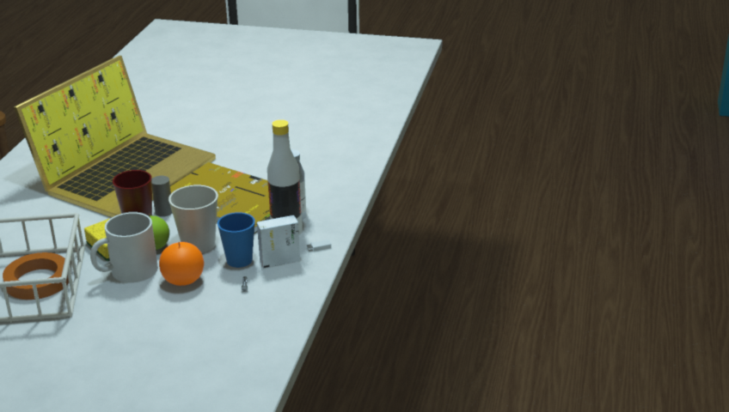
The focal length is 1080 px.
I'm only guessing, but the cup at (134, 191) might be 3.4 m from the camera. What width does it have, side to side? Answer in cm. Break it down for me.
Distance from the camera ≈ 203.8 cm
Edge pixels: (115, 193), (151, 193)
Size in the image = 151 - 115 = 36 px
True size = distance from the camera * size in the image / focal length = 203.8 * 36 / 1080 = 6.8 cm
